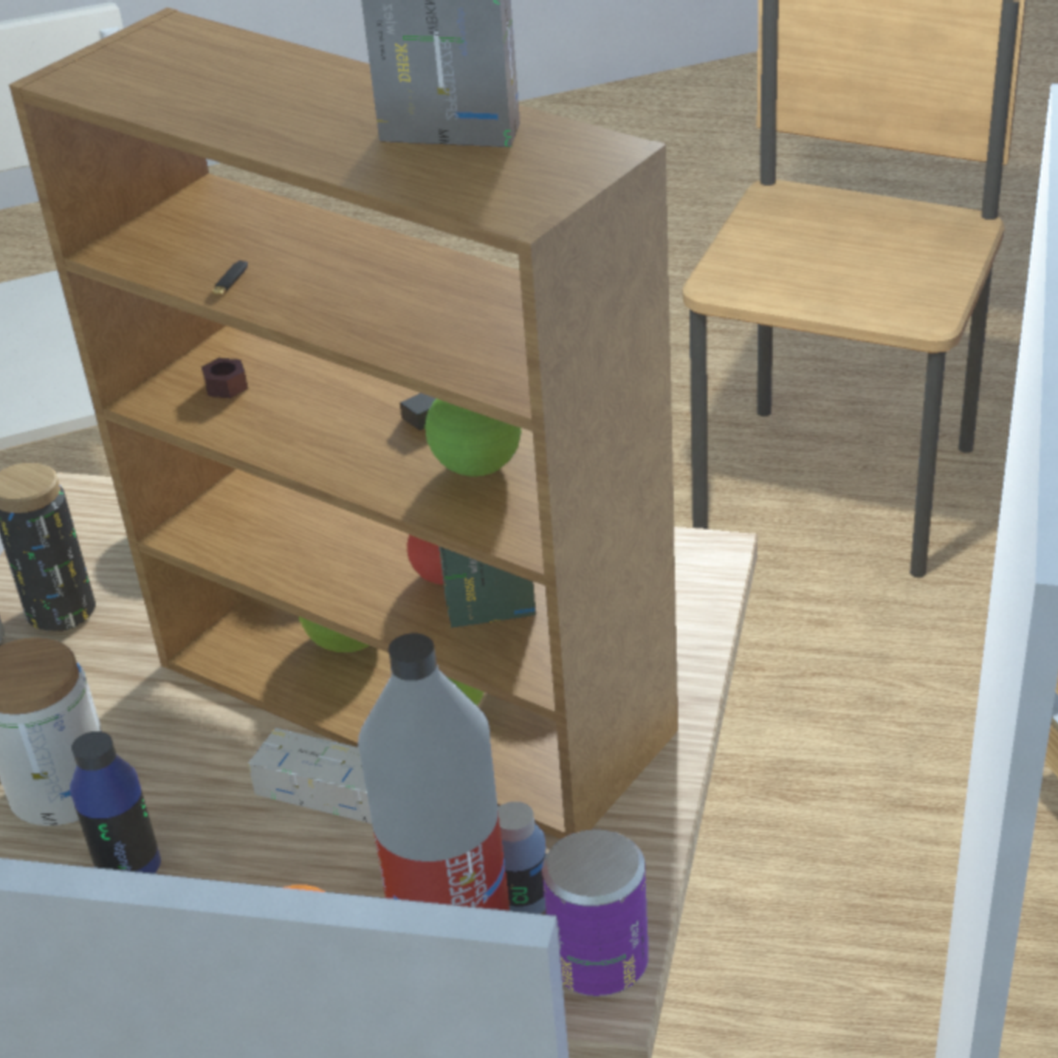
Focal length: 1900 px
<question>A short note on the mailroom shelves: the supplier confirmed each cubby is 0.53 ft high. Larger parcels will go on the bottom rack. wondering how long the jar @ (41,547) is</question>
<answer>Probably 0.5 ft.</answer>
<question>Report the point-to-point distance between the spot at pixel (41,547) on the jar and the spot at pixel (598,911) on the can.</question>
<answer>roughly 2.2 ft</answer>
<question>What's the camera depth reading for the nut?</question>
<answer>Estimated at 5 ft.</answer>
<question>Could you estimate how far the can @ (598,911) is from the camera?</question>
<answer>It's roughly 4.5 ft from the lens.</answer>
